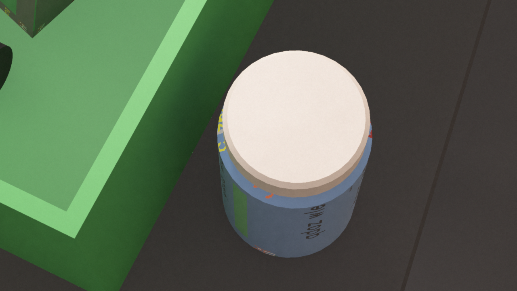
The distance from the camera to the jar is 45 cm.
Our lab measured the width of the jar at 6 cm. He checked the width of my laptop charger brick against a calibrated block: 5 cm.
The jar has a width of 6 cm.
